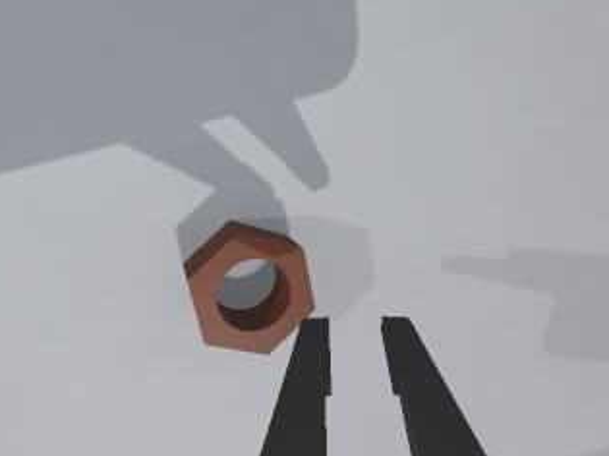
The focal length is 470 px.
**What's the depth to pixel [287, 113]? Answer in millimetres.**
About 167 mm.

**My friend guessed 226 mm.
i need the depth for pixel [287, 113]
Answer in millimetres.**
About 167 mm.

